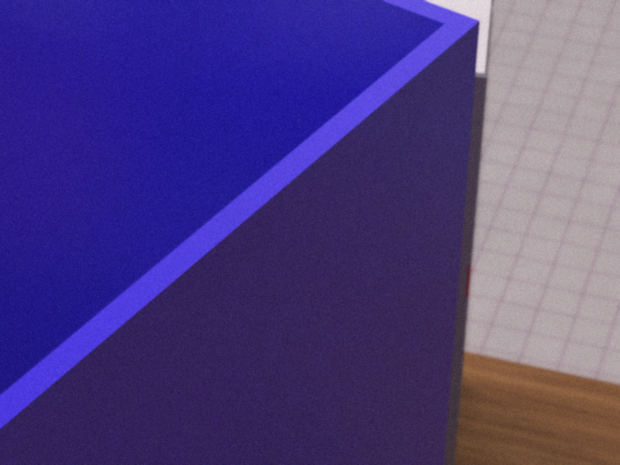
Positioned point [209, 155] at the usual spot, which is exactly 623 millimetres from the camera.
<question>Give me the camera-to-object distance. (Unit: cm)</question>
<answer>62.3 cm.</answer>
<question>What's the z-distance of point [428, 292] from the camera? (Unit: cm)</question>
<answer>58.7 cm.</answer>
